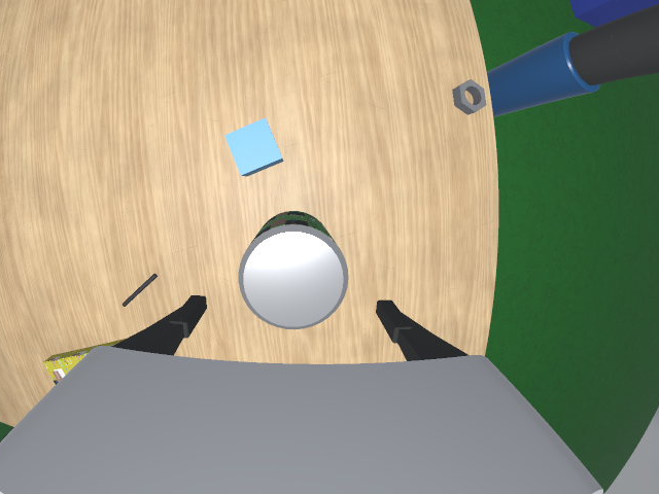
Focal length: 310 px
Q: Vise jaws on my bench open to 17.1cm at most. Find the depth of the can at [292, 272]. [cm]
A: 20.1cm from the camera.
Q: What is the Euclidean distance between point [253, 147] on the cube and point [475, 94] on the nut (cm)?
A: The distance is about 24.3cm.
